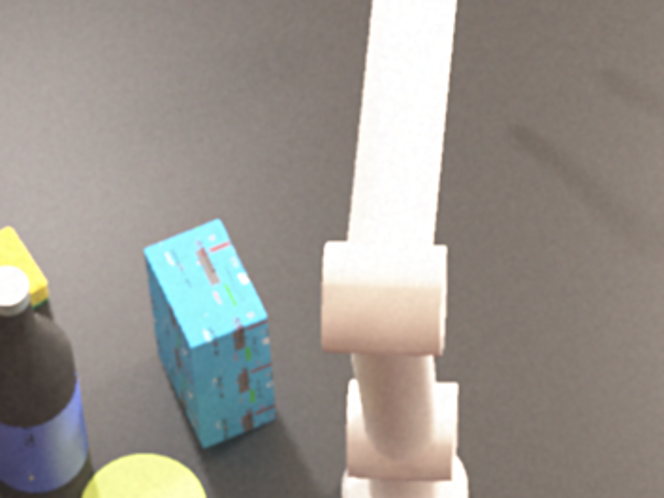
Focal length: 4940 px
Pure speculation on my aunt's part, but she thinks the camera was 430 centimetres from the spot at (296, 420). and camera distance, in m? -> 3.78 metres.
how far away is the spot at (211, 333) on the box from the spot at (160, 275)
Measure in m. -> 0.06 metres.
